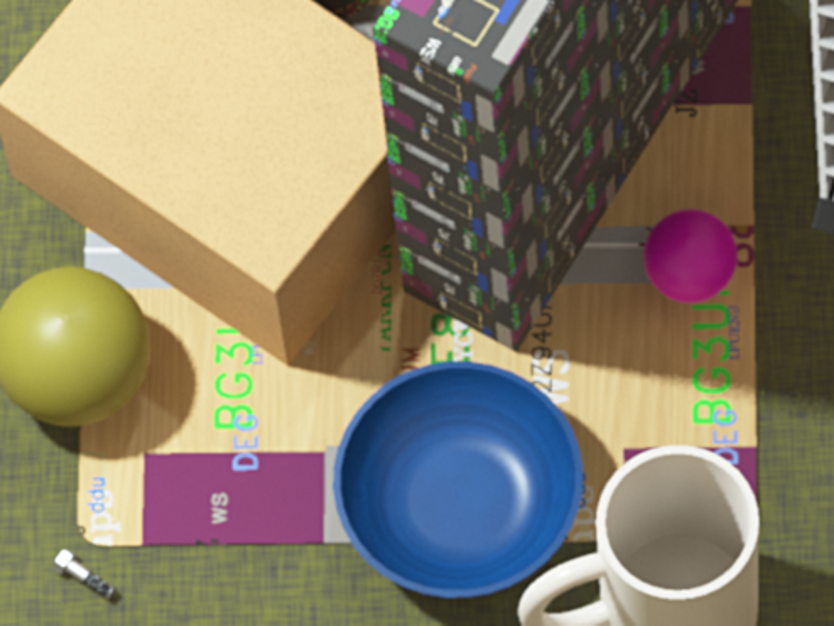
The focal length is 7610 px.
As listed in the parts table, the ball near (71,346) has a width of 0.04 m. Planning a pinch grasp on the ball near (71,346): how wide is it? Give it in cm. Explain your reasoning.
True span = 4.0 cm (your figure)
So the width is 4.0 cm.
